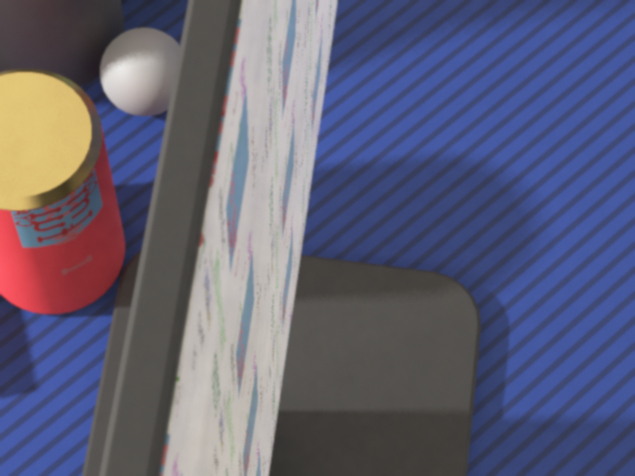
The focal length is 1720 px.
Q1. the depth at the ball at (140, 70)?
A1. The ball at (140, 70) sits about 81.3 centimeters away.

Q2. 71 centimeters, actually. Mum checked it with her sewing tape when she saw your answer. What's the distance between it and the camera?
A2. 71 centimeters from the camera.

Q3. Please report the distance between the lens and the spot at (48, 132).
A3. It's 61.7 centimeters away.

